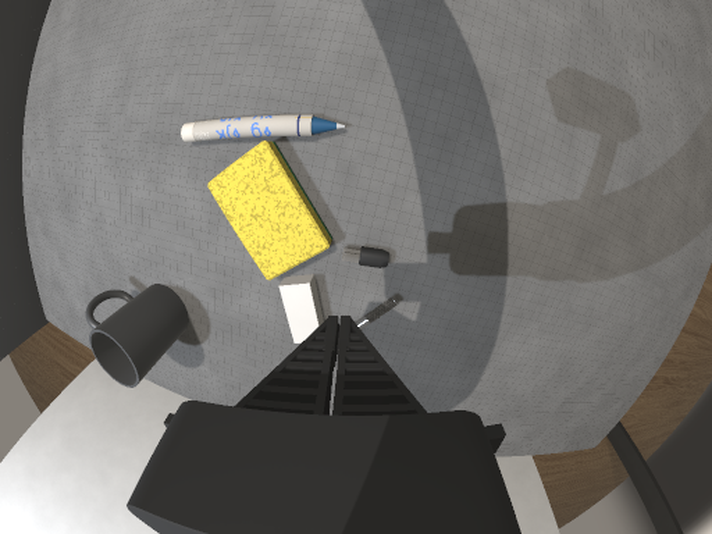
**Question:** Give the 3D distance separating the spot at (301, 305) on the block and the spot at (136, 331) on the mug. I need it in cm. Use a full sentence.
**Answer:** In the real scene, the spot at (301, 305) on the block and the spot at (136, 331) on the mug are separated by 16.8 cm, point to point.

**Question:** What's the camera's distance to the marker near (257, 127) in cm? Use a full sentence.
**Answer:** The marker near (257, 127) sits 20.9 cm from the camera.

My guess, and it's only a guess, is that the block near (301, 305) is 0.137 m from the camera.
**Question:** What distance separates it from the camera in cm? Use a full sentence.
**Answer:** Seen from the camera, the block near (301, 305) lies at a depth of 26.3 cm.

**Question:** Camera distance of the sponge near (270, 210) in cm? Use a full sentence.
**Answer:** The sponge near (270, 210) has a depth from the camera of 22.9 cm.

